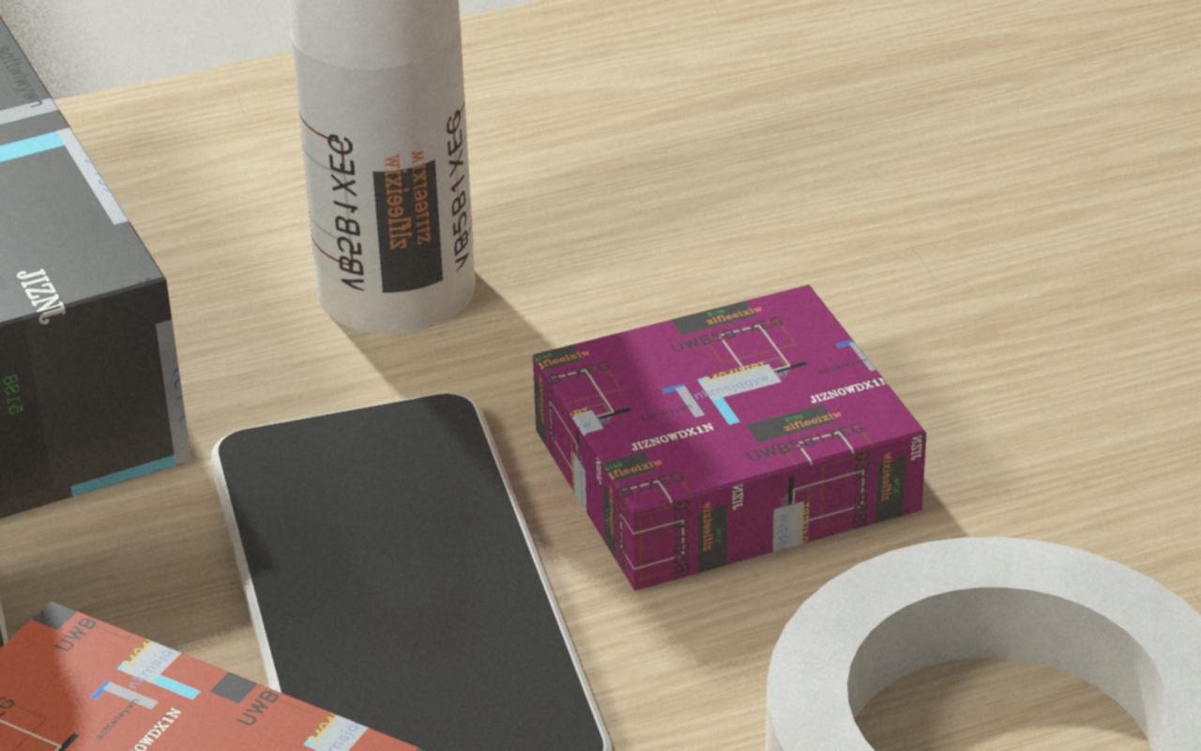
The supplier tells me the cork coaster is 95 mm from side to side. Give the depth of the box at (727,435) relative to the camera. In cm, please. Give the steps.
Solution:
Actual size: about 9.1 cm
Edges: (565, 478), (889, 386)
Size in the image = sqrt((889 - 565)^2 + (478 - 386)^2) = 337 px
Focal length: about 2890 px
Depth = focal length * actual size / size in the image = 2890 * 9.1 / 337 = 78.0 cm
